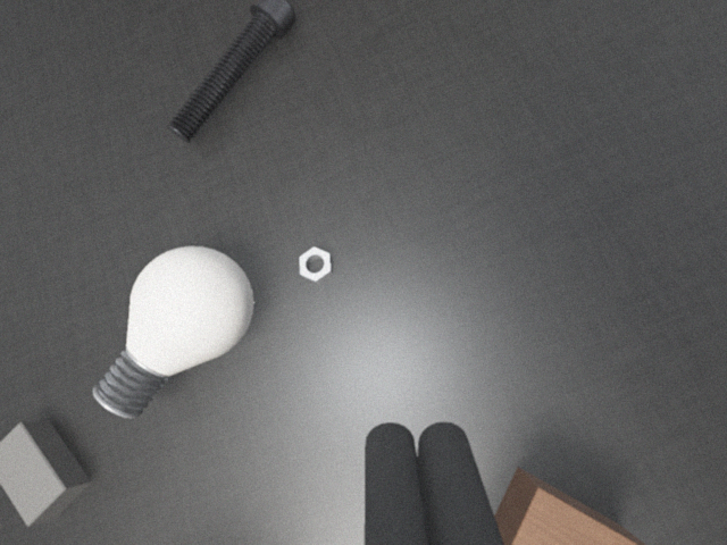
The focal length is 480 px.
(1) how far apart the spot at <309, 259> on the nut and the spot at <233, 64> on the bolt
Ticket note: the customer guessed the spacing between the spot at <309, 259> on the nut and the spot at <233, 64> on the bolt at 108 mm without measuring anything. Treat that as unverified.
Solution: 126 mm
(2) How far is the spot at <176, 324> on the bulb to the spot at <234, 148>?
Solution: 125 mm
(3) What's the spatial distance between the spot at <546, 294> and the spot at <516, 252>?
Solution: 26 mm
